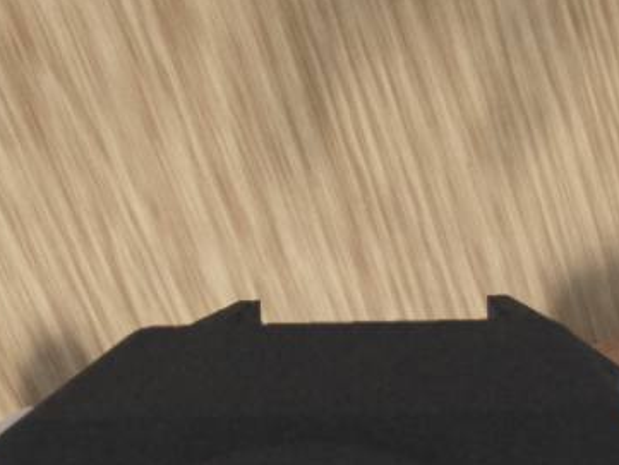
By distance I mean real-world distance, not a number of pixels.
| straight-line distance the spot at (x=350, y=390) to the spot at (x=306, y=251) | 14.4 cm |
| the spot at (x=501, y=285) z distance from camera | 19.4 cm |
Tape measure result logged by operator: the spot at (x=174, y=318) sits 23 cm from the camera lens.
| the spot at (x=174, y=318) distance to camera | 23 cm |
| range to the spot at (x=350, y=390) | 6.6 cm |
